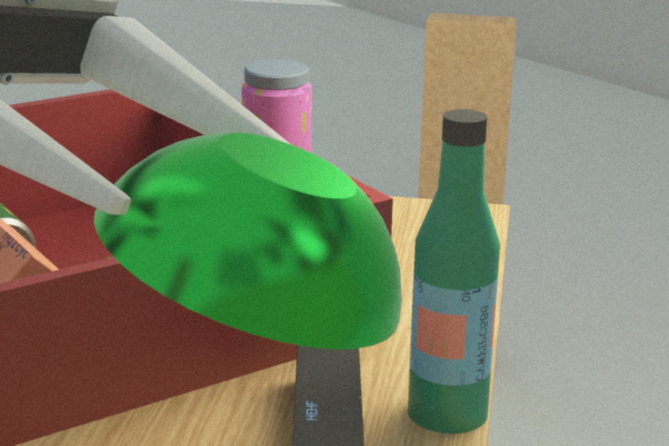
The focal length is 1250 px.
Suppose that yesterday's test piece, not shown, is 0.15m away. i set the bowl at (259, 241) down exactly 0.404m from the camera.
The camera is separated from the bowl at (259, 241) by 0.404m.
